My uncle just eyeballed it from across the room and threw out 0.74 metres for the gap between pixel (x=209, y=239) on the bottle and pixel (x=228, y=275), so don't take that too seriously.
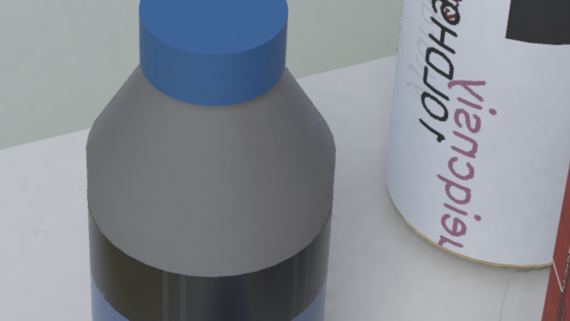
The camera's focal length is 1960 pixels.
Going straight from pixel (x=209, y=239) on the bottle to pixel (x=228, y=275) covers 0.011 metres.
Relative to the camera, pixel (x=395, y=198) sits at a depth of 0.523 metres.
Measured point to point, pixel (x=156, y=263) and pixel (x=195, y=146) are 0.028 metres apart.
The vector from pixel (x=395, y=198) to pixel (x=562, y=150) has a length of 0.056 metres.
